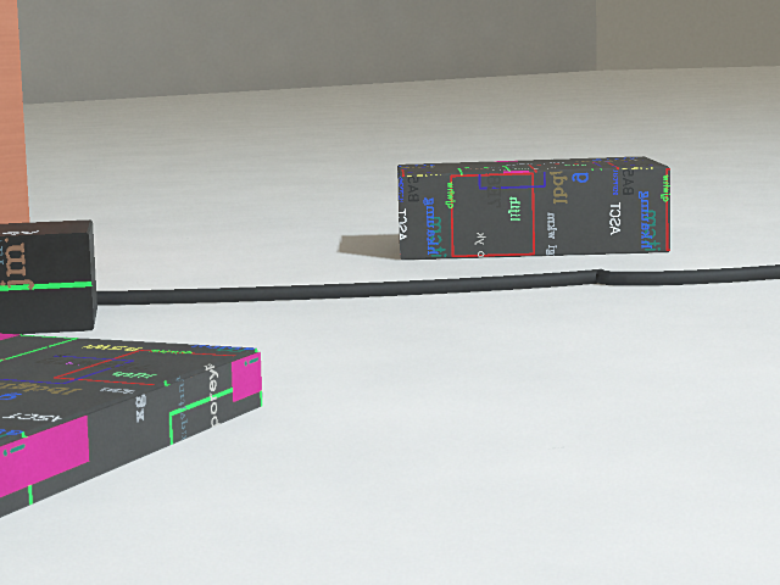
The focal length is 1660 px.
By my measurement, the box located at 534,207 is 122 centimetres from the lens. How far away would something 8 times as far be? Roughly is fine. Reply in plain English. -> Going by the figure you gave, it's 976 centimetres.
